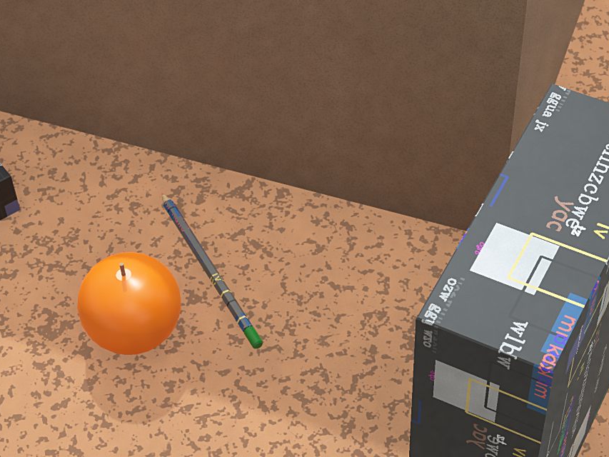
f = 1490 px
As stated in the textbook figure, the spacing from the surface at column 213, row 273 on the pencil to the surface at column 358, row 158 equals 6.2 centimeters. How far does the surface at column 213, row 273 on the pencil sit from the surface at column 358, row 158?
From what you told me, 6.2 centimeters.
